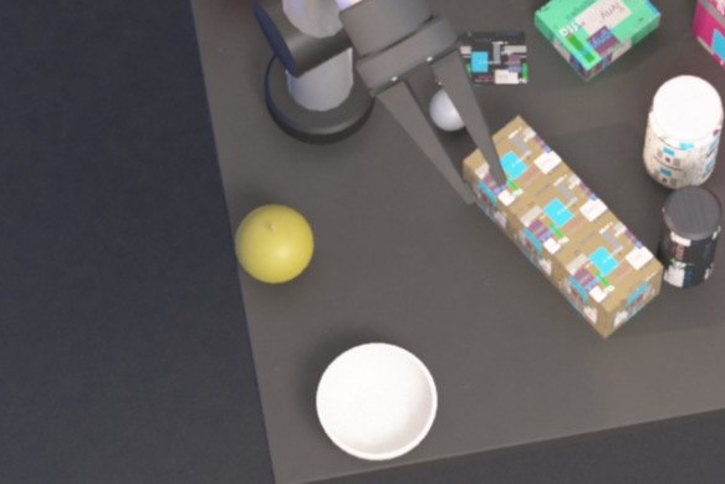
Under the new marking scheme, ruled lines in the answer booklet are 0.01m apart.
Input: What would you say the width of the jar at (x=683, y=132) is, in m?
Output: About 0.06m
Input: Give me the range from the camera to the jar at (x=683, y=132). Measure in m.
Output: About 3.53m
